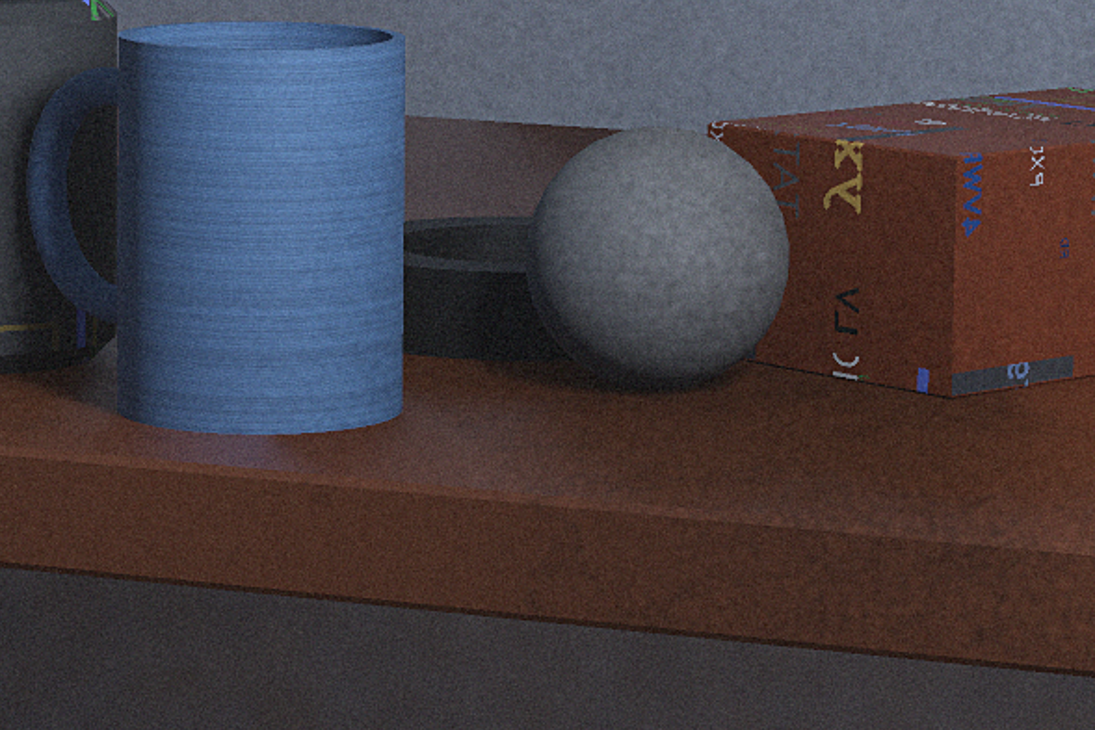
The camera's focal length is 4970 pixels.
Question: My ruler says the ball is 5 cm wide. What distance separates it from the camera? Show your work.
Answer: Physical size = 5.0 cm, as given
Opposite edges: (527, 258), (787, 258)
Apparent size = 787 - 527 = 260 px
Depth = focal length * physical size / apparent size = 4970 * 5.0 / 260 = 95.6 cm
